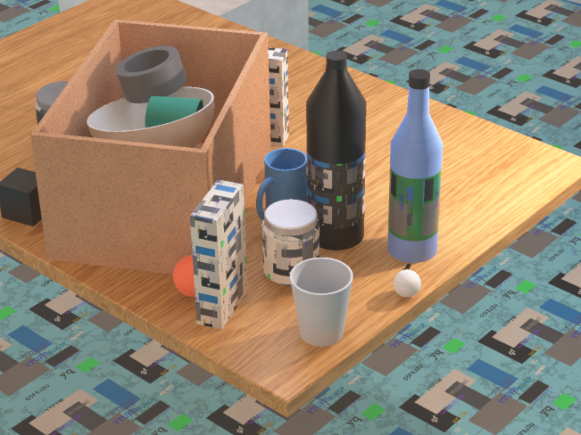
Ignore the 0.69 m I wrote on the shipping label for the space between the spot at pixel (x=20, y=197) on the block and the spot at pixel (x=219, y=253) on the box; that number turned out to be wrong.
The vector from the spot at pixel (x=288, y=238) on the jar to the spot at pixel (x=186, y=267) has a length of 0.15 m.
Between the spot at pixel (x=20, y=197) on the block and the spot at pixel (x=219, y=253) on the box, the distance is 0.43 m.
